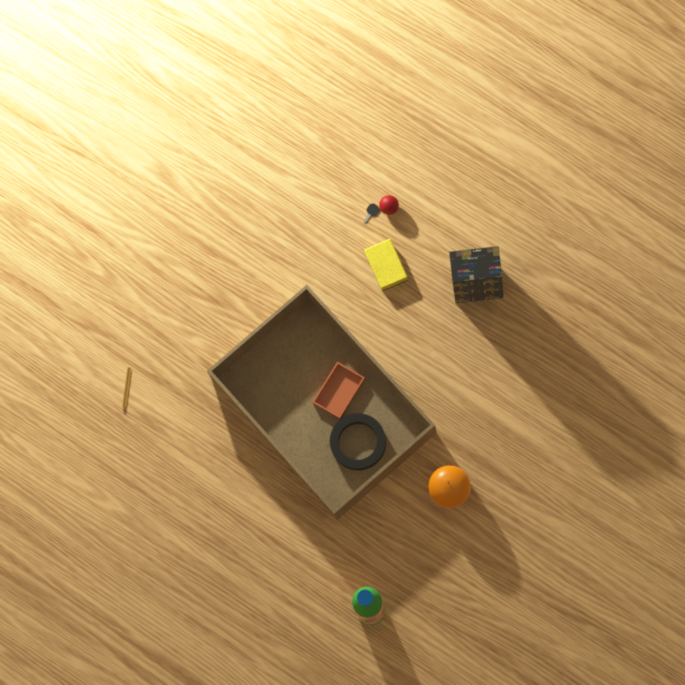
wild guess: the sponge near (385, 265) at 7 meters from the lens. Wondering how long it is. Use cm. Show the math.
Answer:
Depth ≈ 520.7 cm
Edge pixels: (377, 244), (395, 285)
Size in pixels = √((395 - 377)² + (285 - 244)²) = 45 px
Focal length ≈ 2630 px
True size = depth · size in pixels / focal length = 520.7 · 45 / 2630 = 8.9 cm
